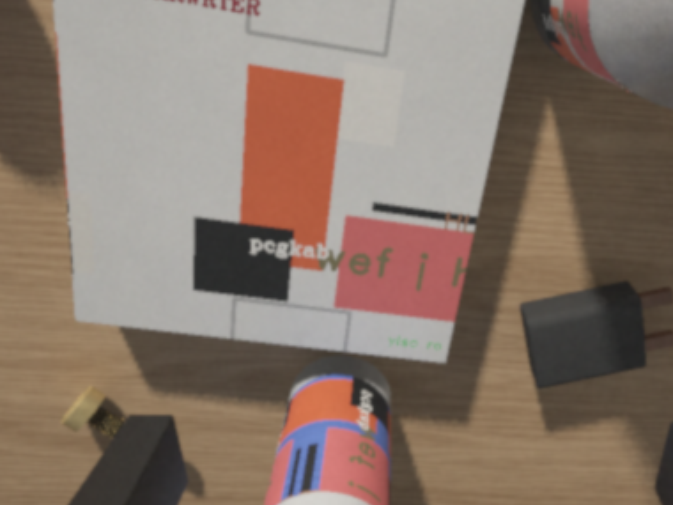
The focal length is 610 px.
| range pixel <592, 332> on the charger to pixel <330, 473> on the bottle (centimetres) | 12 |
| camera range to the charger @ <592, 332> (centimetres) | 24.3 |
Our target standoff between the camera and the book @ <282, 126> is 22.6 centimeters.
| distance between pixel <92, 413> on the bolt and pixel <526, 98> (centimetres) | 22.8 |
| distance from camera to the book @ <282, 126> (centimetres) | 21.4 |
